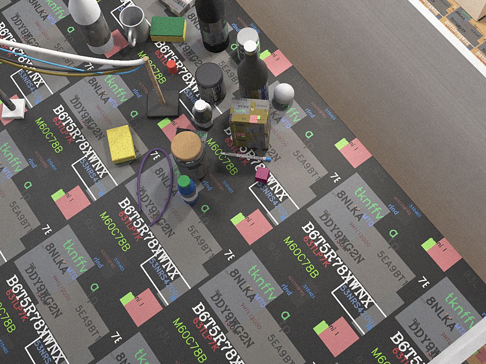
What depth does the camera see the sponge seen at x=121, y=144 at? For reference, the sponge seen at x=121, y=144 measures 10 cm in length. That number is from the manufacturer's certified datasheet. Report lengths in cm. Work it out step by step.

Real size = 10.0 cm, as given
Edges: (117, 127), (124, 162)
Size in the image = √((124 - 117)² + (162 - 127)²) = 36 px
Focal length ≈ 640 px
Depth = focal length × real size / size in the image = 640 × 10.0 / 36 = 177.8 cm
